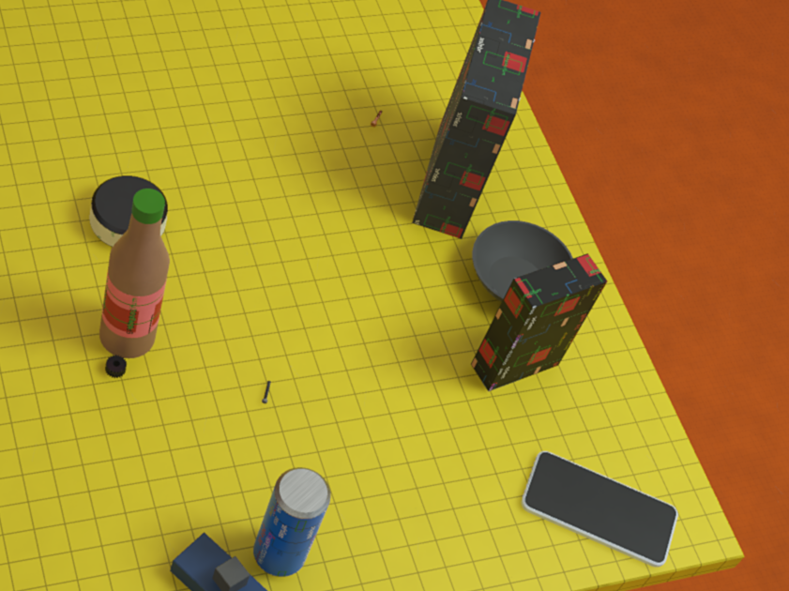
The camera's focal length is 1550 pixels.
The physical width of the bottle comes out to 6 centimeters.
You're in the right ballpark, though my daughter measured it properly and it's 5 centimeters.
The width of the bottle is 5 centimeters.
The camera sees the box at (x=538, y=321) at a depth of 137 centimeters.
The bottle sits 131 centimeters from the camera.
